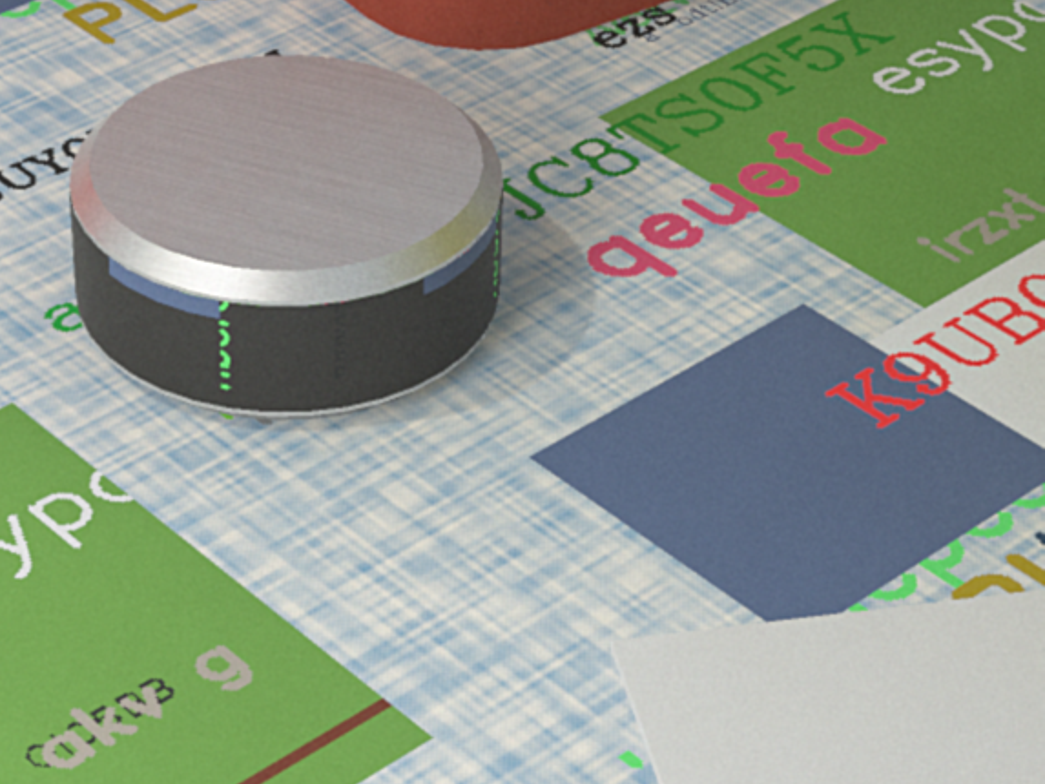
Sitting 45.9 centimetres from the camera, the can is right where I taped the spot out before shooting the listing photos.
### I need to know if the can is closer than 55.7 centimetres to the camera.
Yes

